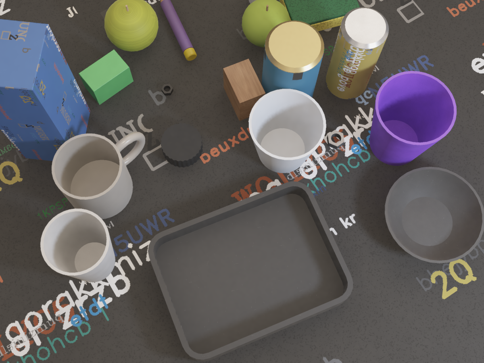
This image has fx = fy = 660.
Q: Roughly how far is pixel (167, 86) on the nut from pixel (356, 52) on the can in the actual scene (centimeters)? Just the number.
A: 25
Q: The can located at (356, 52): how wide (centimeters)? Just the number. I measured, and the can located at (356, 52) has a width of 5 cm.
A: 5
